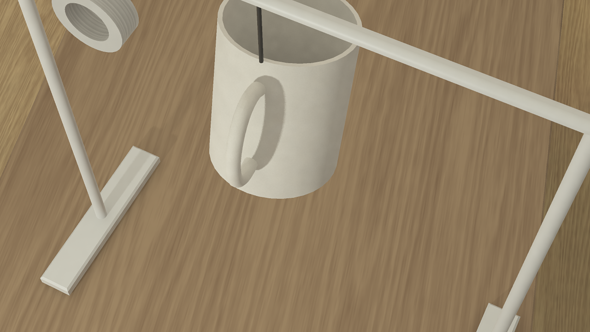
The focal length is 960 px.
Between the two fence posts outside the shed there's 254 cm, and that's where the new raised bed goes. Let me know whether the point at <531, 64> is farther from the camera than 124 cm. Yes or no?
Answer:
No.
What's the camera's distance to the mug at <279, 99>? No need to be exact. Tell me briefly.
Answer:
Approximately 59 cm.
